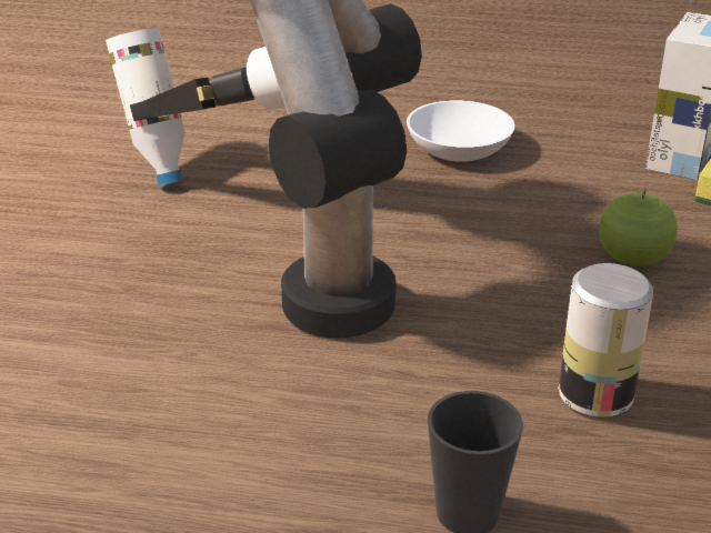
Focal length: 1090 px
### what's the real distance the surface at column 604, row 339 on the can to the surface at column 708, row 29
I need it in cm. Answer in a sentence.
It's about 53.9 centimetres.

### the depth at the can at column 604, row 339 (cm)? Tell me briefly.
Close to 89.8 centimetres.

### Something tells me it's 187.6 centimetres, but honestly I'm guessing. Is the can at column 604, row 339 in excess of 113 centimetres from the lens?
No.

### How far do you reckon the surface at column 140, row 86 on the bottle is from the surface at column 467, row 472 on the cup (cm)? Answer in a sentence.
I get 65.8 centimetres.

